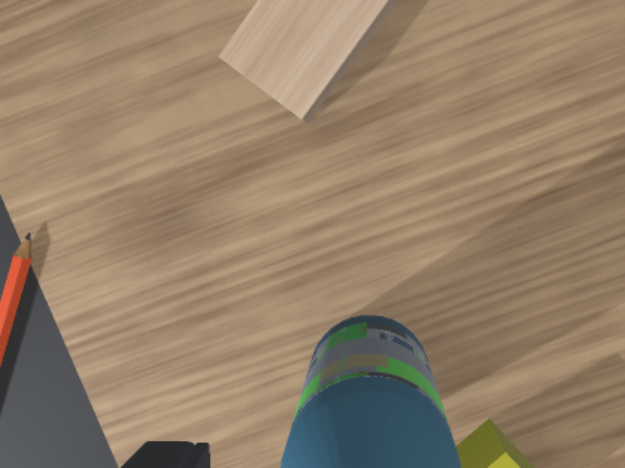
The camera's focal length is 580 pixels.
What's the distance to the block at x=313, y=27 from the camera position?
254 millimeters
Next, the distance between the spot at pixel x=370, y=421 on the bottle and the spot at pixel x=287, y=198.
135 millimeters
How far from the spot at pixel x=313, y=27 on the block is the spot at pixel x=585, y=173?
146 millimeters
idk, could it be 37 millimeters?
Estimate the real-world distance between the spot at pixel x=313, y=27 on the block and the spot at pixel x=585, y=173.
146 millimeters
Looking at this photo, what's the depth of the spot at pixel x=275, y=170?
288 millimeters
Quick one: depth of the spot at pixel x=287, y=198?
289 millimeters
